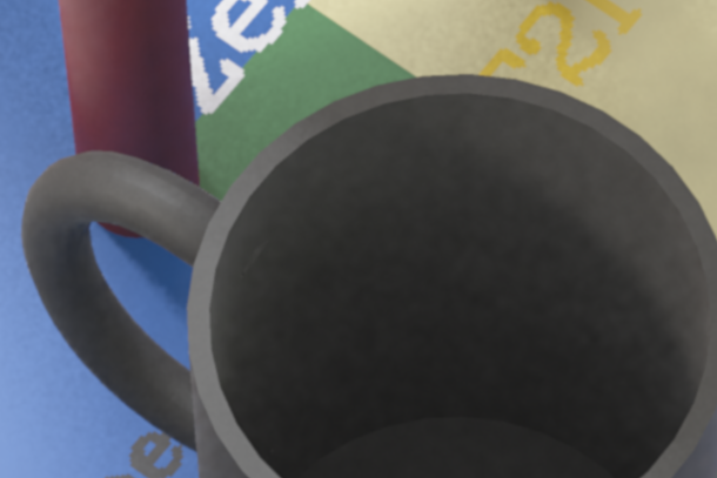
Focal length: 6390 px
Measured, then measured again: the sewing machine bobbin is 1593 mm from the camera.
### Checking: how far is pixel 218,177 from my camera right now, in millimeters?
997 mm

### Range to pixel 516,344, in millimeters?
947 mm

